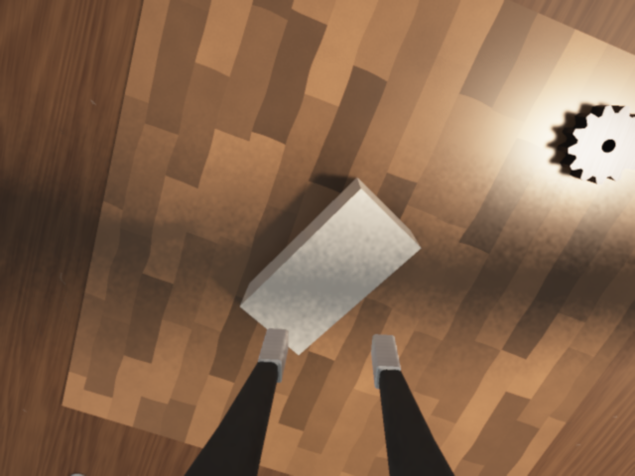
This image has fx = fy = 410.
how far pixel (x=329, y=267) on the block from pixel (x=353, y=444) From pixel (x=329, y=267) on the block to pixel (x=353, y=444) it is 171 millimeters.
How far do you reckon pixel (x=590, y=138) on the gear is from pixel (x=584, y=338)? Between pixel (x=590, y=138) on the gear and pixel (x=584, y=338), the distance is 142 millimeters.
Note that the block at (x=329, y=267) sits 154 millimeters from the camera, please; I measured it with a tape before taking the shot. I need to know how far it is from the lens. The block at (x=329, y=267) has a depth from the camera of 154 millimeters.
